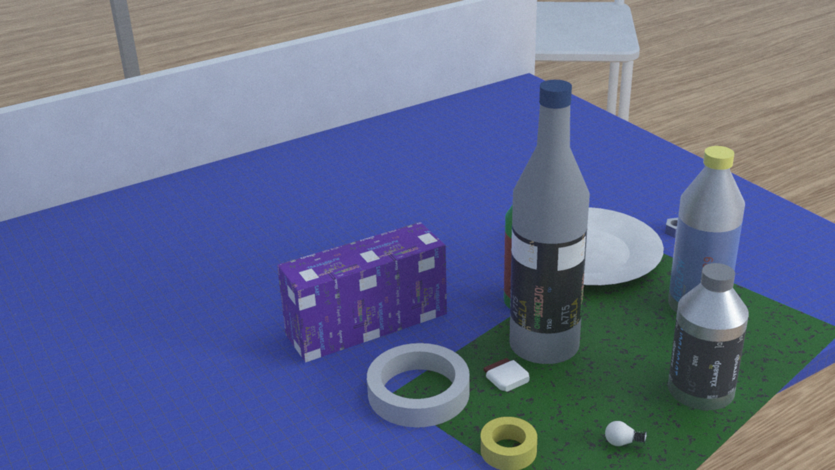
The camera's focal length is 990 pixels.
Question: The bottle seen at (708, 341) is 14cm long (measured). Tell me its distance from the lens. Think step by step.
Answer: Physical size ~ 14.0 cm (from the question)
Endpoints: (696, 409), (721, 263)
Apparent size = sqrt((721 - 696)**2 + (409 - 263)**2) = 148 px
Depth = focal length * physical size / apparent size = 990 * 14.0 / 148 = 93.6 cm
